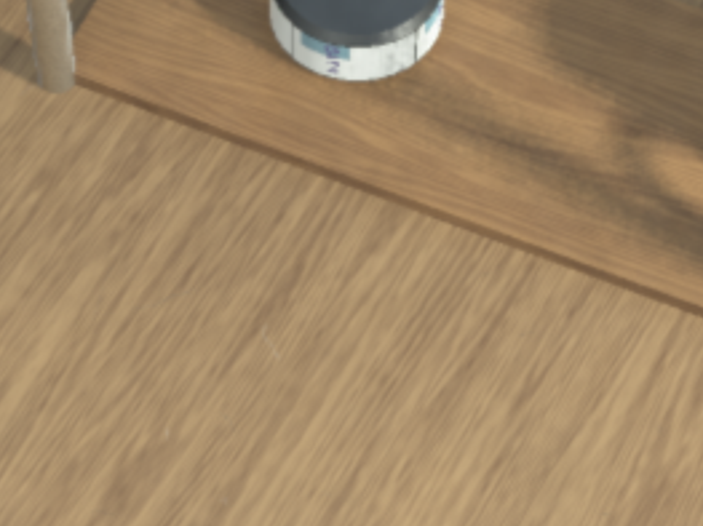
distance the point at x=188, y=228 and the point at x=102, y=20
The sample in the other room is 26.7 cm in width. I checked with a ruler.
12.6 cm.
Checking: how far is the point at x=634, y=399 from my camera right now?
115.1 cm.
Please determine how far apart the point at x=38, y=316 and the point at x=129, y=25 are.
16.8 cm.
